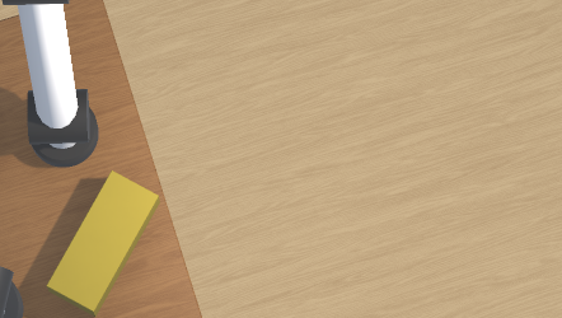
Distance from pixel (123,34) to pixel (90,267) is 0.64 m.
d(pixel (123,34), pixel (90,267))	0.64 m.
